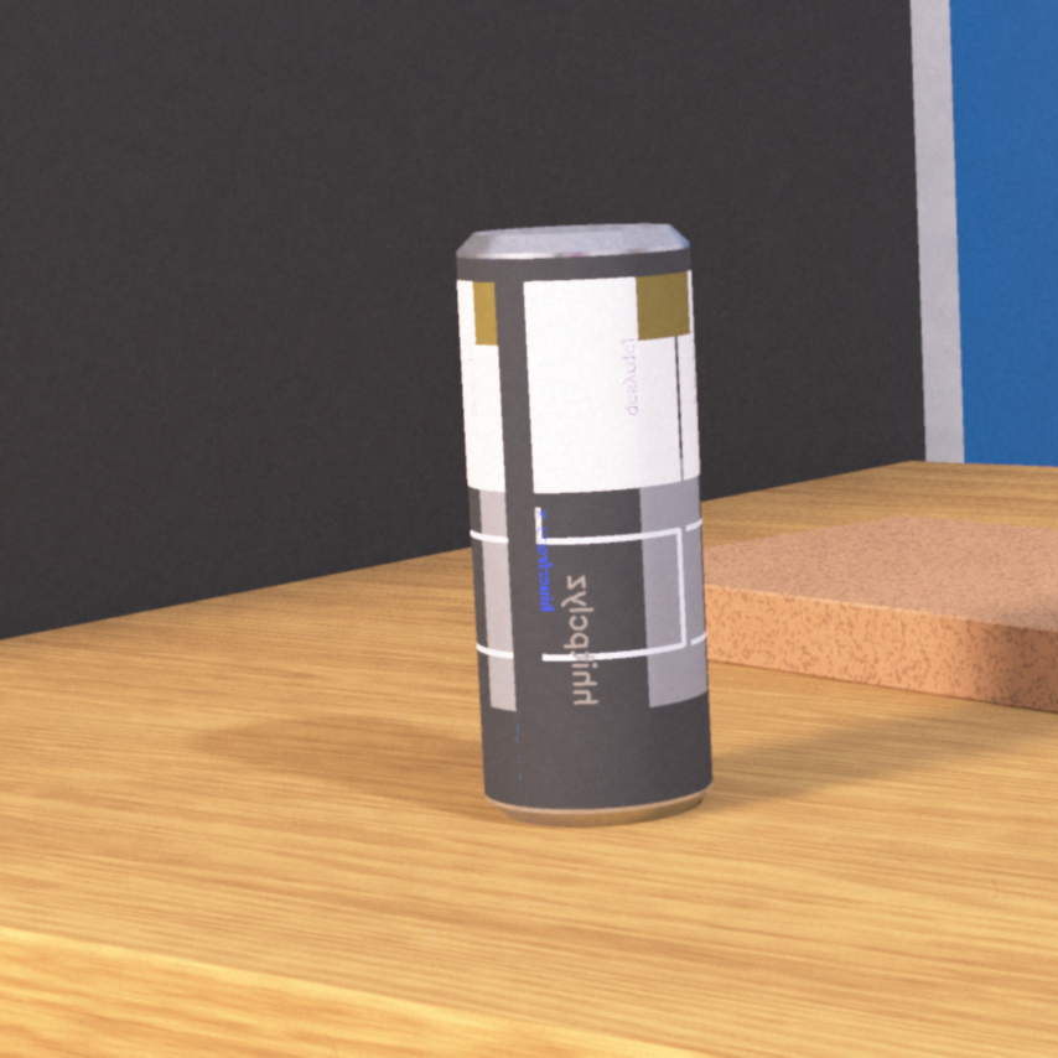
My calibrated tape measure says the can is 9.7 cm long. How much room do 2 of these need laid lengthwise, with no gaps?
19.4 cm

